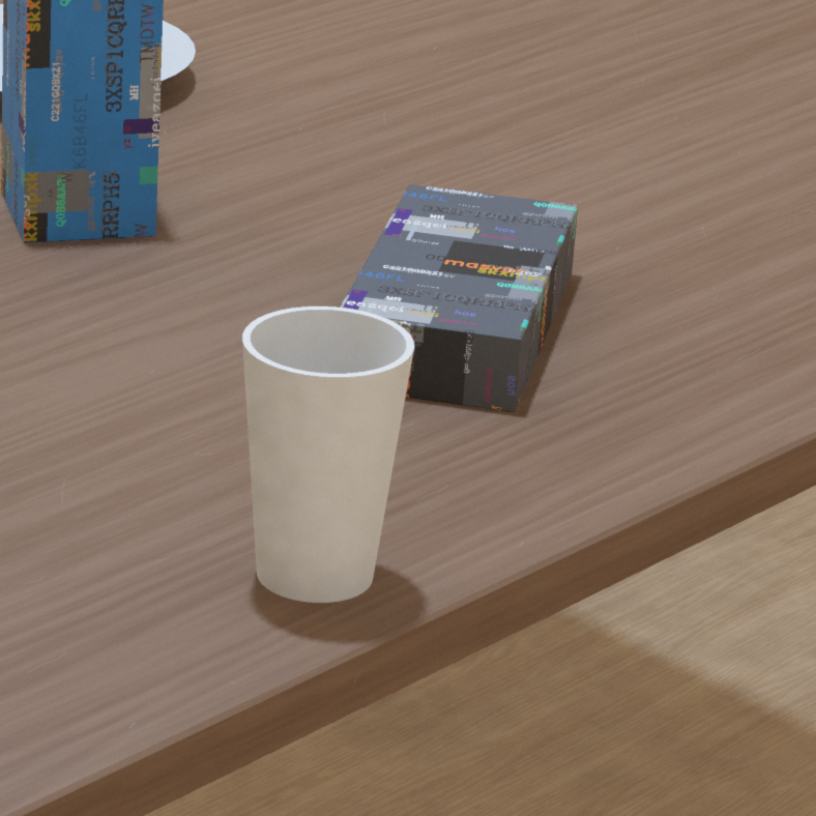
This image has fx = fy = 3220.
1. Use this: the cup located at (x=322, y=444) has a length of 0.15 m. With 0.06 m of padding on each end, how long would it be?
0.27 m.
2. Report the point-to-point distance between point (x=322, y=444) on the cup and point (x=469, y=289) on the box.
About 0.33 m.
